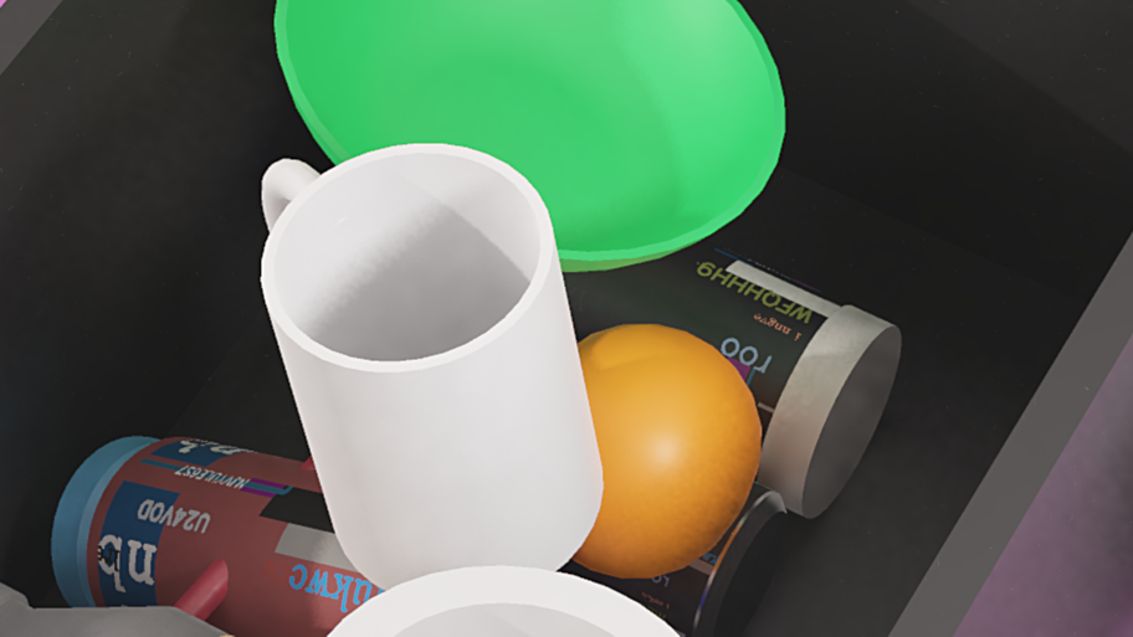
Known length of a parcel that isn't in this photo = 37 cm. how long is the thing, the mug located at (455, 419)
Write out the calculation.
Depth ≈ 96.9 cm
Endpoints: (385, 149), (471, 566)
Span in the image = sqrt((471 - 385)^2 + (566 - 149)^2) = 426 px
Focal length ≈ 3890 px
True span = depth * span in the image / focal length = 96.9 * 426 / 3890 = 10.6 cm
